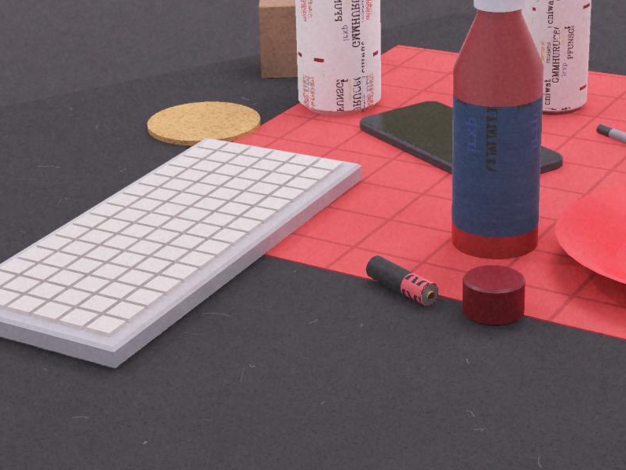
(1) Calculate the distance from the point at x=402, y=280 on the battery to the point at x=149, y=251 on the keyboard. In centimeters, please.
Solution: 15.8
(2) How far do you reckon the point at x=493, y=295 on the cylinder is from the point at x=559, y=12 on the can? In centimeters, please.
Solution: 35.7
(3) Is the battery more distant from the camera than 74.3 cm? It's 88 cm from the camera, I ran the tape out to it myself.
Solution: Yep.
